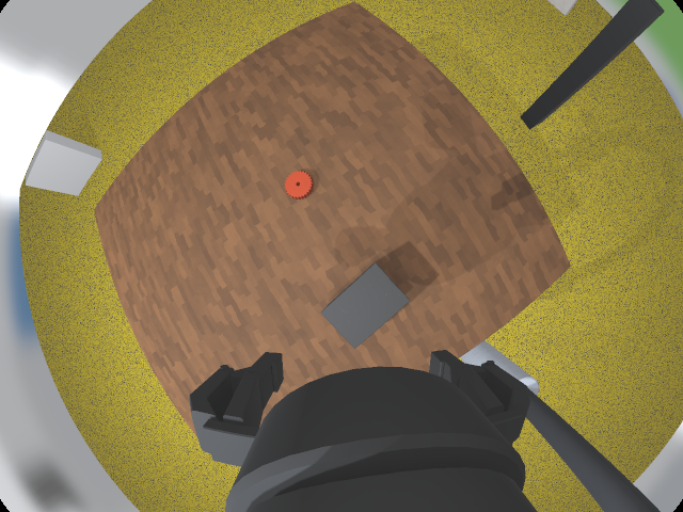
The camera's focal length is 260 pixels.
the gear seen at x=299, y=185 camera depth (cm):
45.9
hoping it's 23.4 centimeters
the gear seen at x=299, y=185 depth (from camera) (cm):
45.9
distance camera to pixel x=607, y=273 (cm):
104.7
